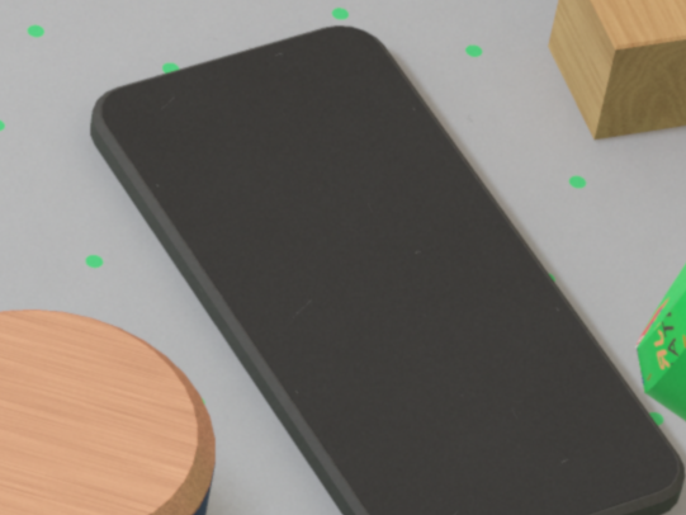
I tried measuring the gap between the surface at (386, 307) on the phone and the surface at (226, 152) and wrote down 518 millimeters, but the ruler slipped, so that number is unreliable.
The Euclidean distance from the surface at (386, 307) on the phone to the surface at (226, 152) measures 56 millimeters.
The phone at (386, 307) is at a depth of 1381 millimeters.
